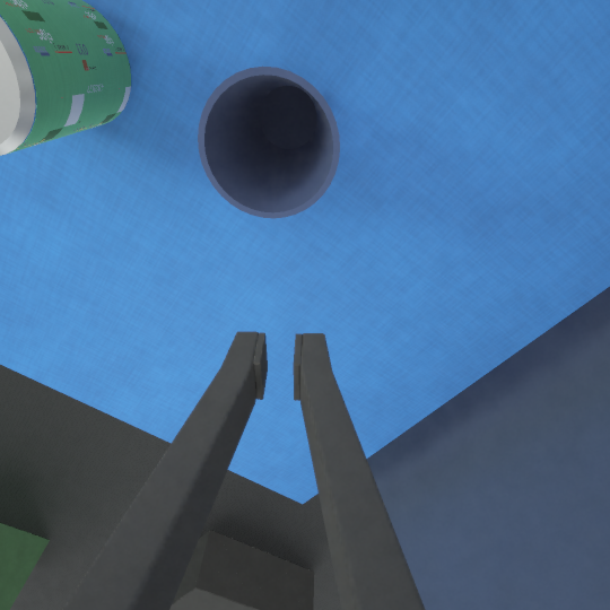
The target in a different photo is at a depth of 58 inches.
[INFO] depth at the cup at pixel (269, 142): 10.7 inches
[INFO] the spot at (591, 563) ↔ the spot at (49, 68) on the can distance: 19.6 inches
